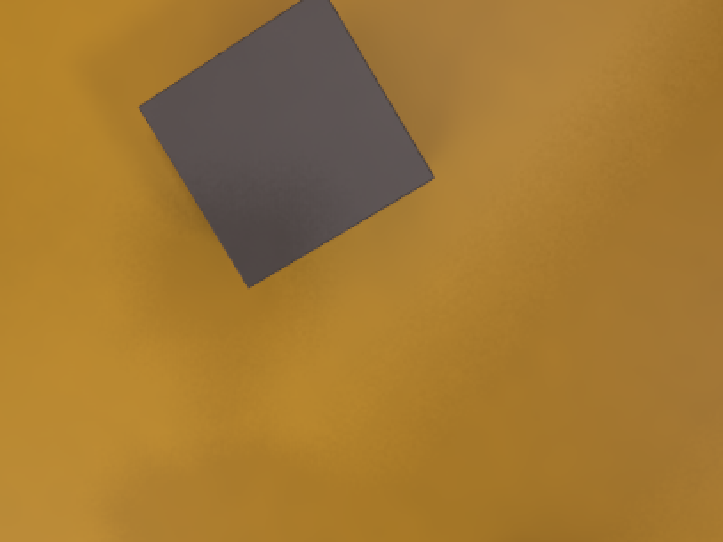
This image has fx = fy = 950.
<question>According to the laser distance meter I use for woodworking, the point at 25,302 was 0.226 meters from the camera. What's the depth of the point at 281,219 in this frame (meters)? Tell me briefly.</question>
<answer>The camera is 0.182 meters from the point at 281,219.</answer>
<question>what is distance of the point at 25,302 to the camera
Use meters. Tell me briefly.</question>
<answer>That's 0.226 meters.</answer>
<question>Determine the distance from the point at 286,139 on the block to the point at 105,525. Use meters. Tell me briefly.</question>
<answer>I get 0.116 meters.</answer>
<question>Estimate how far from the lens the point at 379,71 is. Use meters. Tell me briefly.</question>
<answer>The depth is 0.219 meters.</answer>
